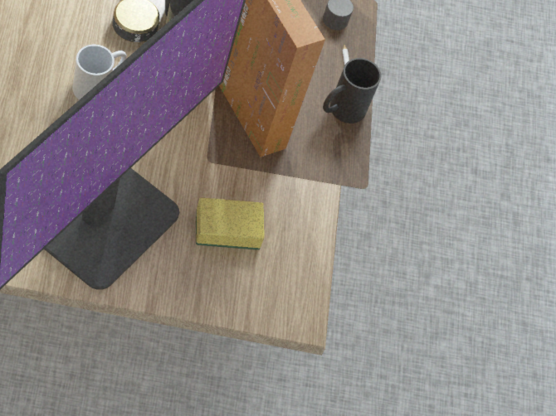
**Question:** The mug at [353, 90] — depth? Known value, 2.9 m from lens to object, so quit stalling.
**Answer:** 2.9 m

